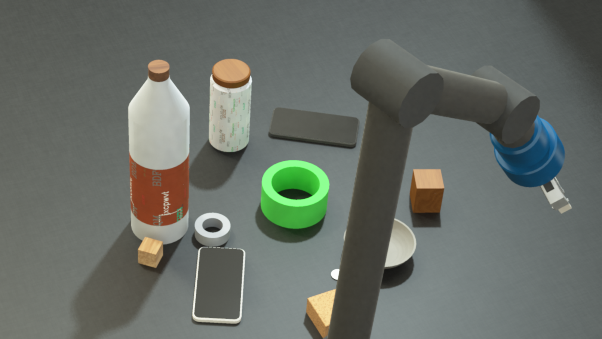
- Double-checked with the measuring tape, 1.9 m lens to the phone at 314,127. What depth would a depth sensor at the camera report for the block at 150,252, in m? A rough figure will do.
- approximately 1.7 m
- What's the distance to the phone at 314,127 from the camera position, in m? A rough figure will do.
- 1.9 m
